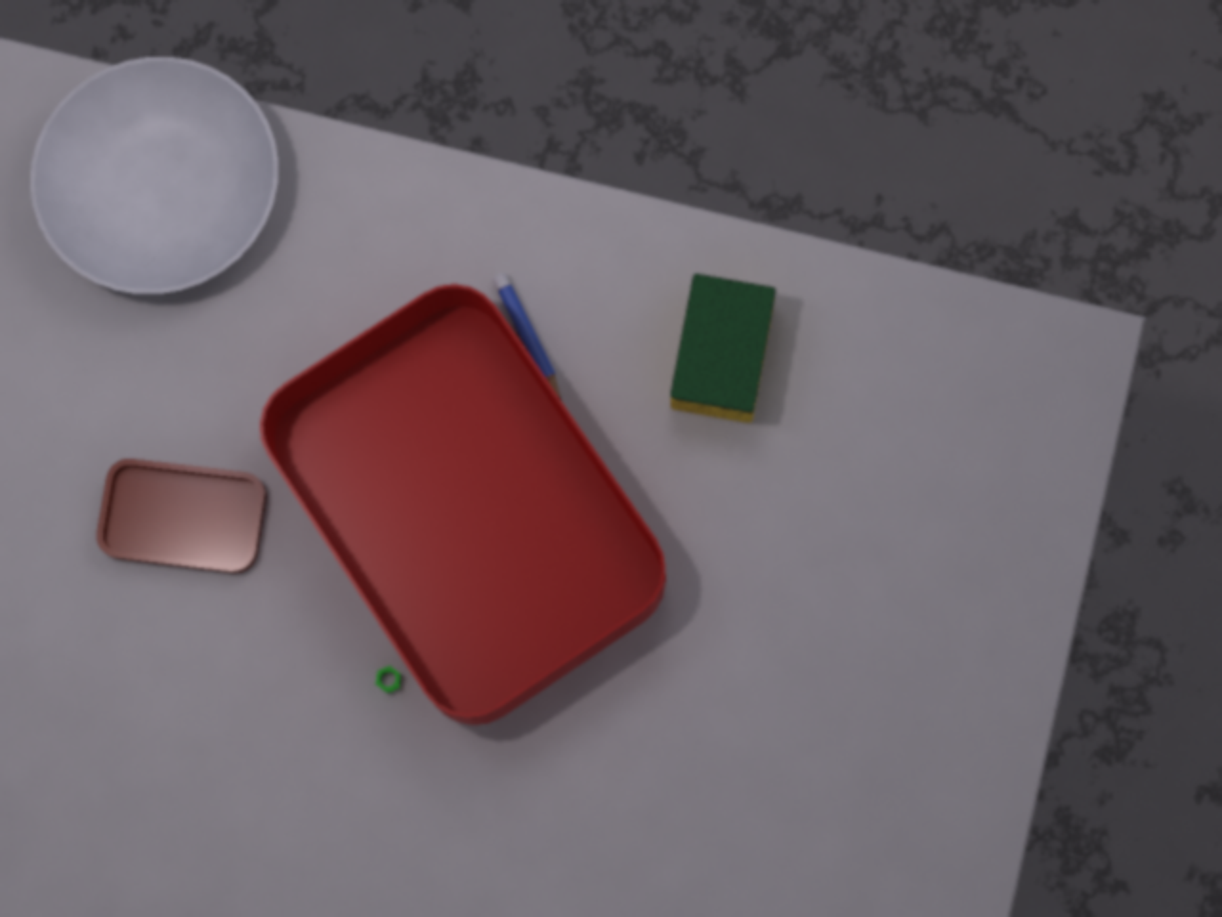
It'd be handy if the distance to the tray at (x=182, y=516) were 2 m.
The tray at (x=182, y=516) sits 1.6 m from the camera.
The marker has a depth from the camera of 1.7 m.
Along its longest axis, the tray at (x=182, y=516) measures 0.1 m.
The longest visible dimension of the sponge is 0.1 m.
